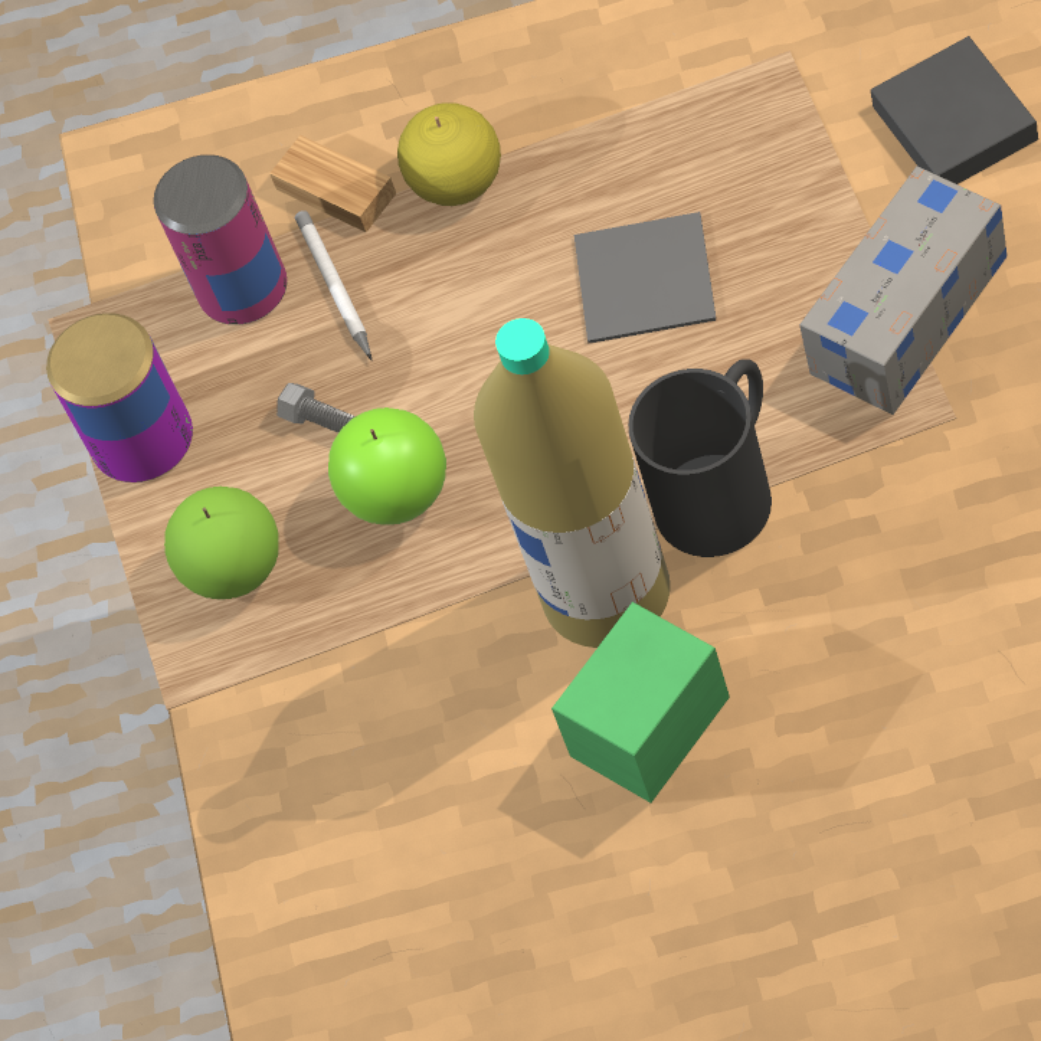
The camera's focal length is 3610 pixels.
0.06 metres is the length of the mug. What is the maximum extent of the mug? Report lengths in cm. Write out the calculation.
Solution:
True span: about 6.0 cm (your figure)
Answer: 6.0 cm
